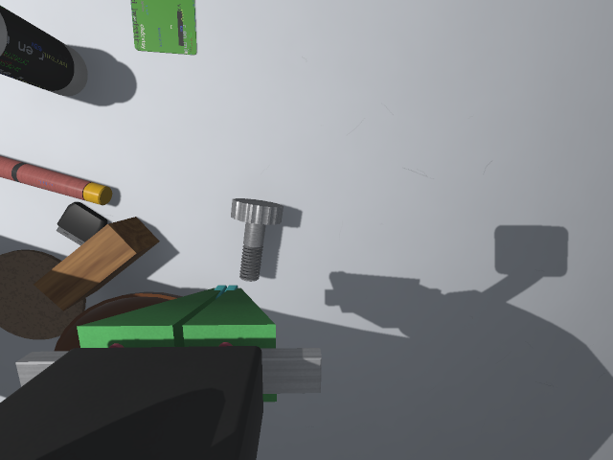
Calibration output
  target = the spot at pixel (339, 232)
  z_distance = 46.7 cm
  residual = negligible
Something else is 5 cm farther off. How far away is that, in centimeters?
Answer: 51.7 cm
